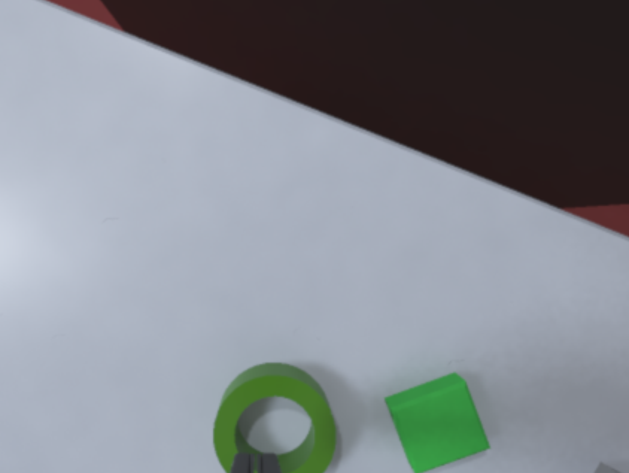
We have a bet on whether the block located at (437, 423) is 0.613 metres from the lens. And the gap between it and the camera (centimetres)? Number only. 20.8
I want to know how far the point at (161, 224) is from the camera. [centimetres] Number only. 21.2
